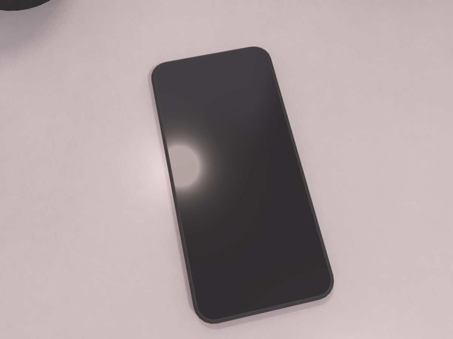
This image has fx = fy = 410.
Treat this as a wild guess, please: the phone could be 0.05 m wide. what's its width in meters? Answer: 0.07
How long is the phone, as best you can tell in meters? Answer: 0.14
